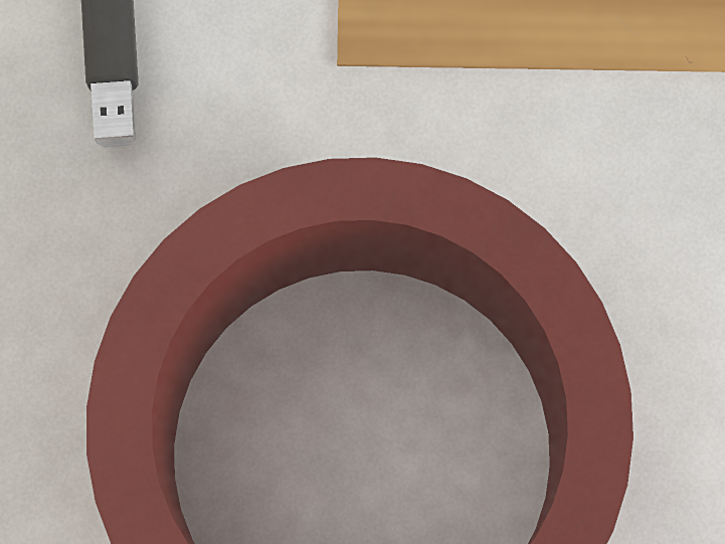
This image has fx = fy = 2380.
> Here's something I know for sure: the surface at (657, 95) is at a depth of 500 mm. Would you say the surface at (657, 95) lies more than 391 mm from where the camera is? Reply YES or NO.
YES
